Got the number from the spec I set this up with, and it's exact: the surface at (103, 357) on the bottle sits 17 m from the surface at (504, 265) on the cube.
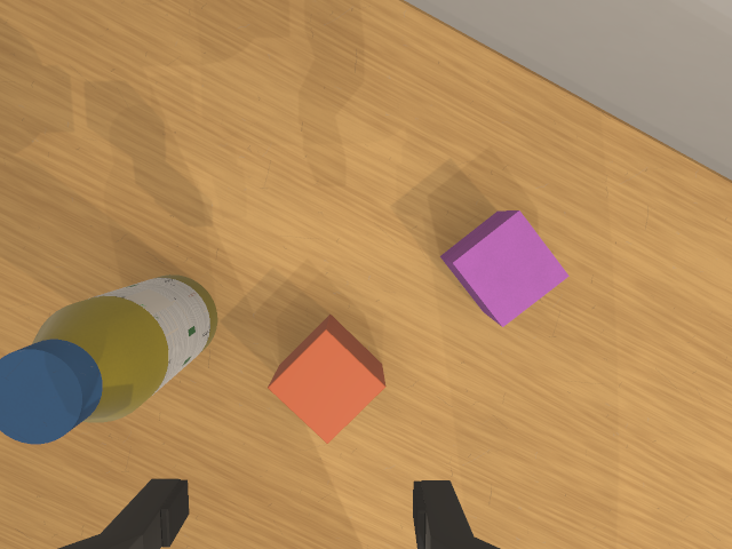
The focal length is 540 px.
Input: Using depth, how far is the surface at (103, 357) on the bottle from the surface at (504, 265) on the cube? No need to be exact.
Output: It looks closer to 17 centimeters, so I'd double-check that 17 m.
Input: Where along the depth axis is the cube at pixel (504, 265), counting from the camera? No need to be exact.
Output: about 25 centimeters
